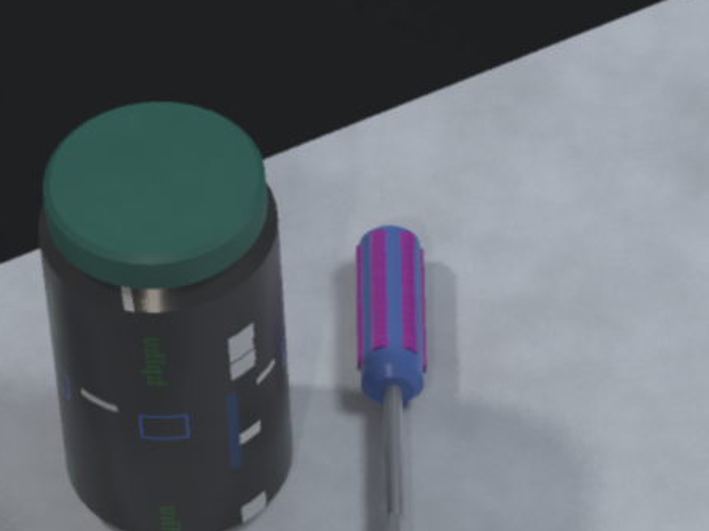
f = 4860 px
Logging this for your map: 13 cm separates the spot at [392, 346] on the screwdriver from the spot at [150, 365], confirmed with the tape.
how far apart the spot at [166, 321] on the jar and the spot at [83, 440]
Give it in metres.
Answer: 0.08
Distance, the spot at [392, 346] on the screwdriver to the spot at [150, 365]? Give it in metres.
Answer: 0.13
